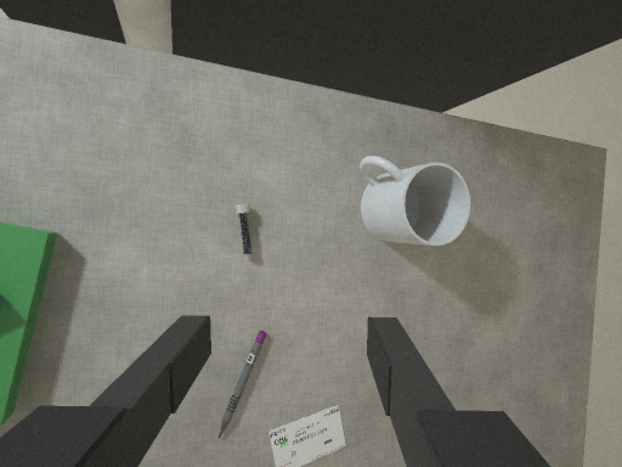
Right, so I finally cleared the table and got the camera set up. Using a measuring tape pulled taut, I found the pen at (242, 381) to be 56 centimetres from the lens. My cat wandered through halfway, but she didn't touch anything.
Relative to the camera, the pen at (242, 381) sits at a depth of 56 centimetres.
